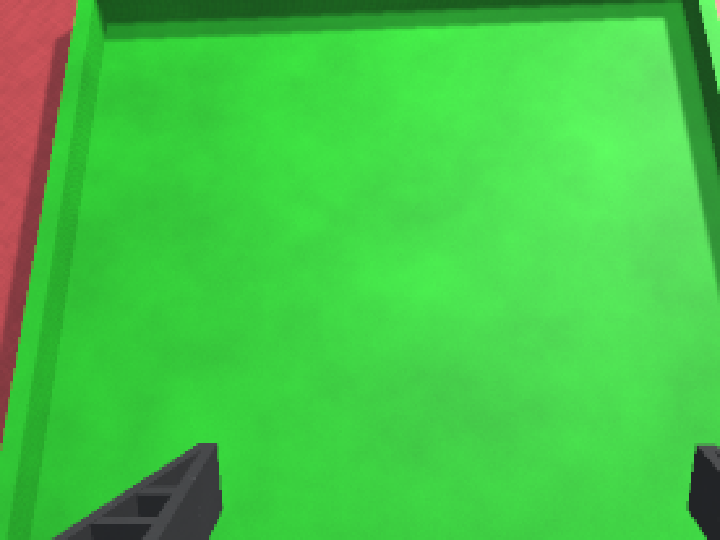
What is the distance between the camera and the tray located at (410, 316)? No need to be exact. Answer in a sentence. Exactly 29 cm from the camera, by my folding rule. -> The depth is 29 cm.
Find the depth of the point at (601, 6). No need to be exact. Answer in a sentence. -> It's 35 cm away.
